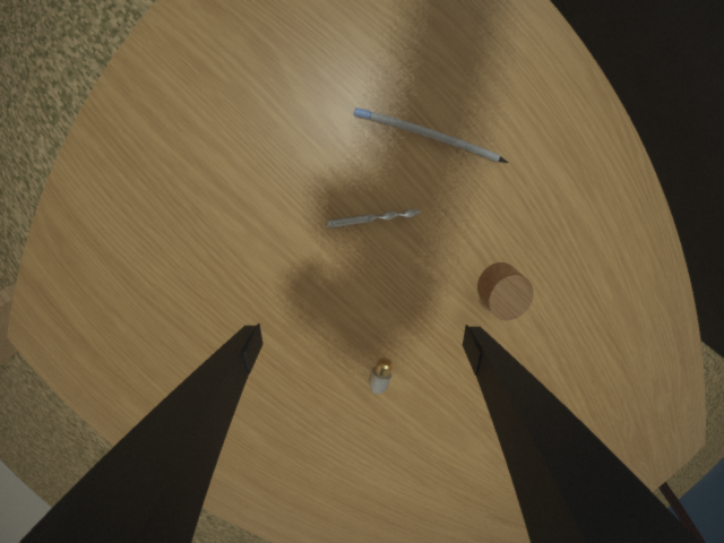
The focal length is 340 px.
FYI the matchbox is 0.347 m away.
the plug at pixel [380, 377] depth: 0.327 m.
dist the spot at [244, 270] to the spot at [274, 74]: 0.179 m.
